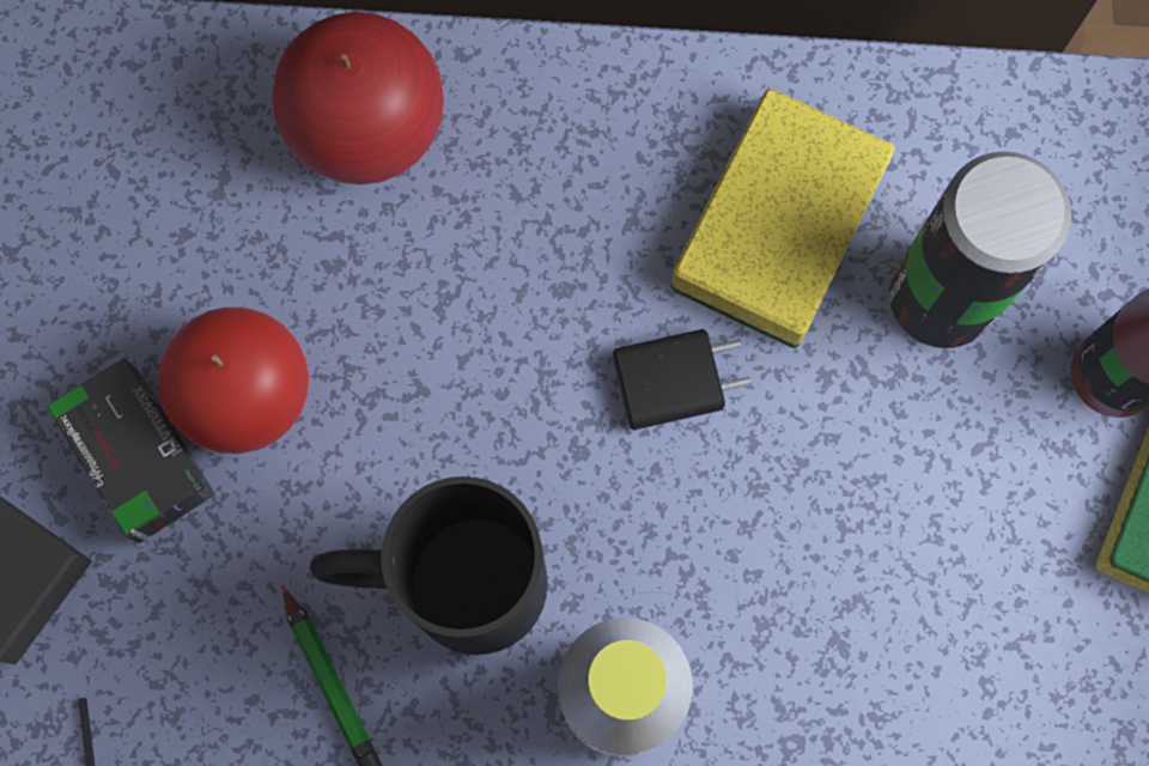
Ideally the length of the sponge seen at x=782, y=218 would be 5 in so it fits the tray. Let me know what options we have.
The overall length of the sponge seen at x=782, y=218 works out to 4.4 in.
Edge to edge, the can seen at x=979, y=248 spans 2.1 in.
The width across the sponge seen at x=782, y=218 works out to 2.7 in.
